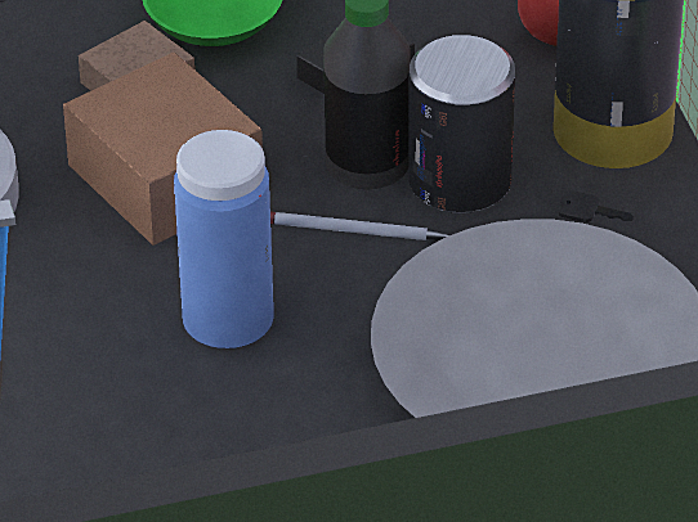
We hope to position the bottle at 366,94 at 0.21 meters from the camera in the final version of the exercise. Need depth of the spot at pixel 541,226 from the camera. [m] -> 2.18
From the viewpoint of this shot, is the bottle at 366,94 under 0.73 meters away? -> No.
